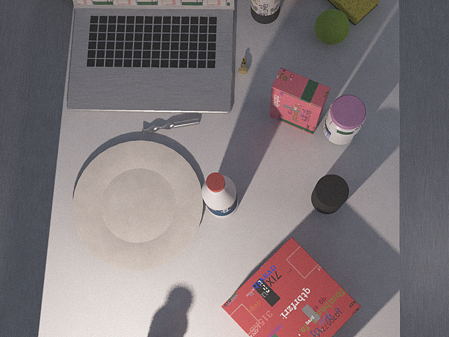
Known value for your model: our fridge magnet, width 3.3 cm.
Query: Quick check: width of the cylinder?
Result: 5.9 cm
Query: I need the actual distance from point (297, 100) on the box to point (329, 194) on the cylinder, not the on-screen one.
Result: 18 cm
